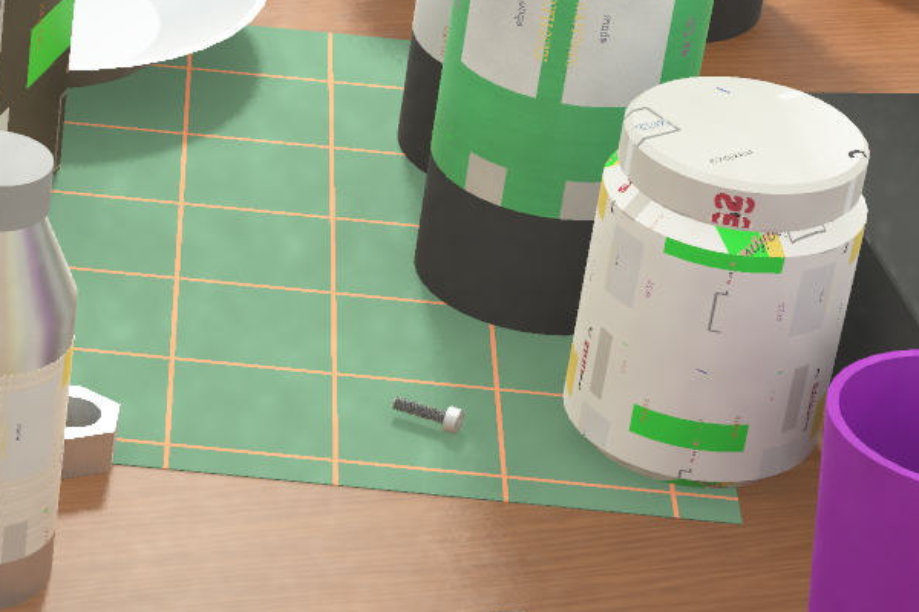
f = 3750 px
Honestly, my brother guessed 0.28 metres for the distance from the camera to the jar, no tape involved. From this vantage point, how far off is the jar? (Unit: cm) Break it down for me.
Physical span ~ 11.7 cm
Edge pixels: (671, 483), (760, 81)
Span in the image = sqrt((760 - 671)**2 + (483 - 81)**2) = 412 px
Distance from the camera = focal length * physical span / span in the image = 3750 * 11.7 / 412 = 106.5 cm
